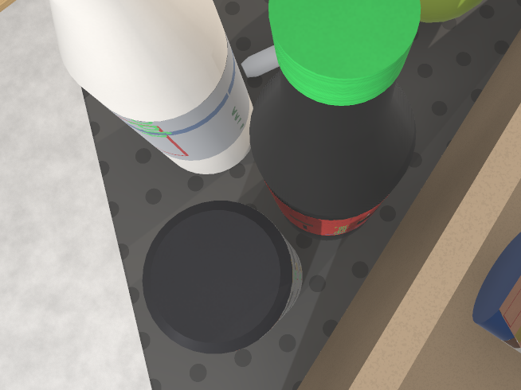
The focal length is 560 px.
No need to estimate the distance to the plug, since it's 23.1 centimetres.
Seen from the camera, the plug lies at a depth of 23.1 centimetres.
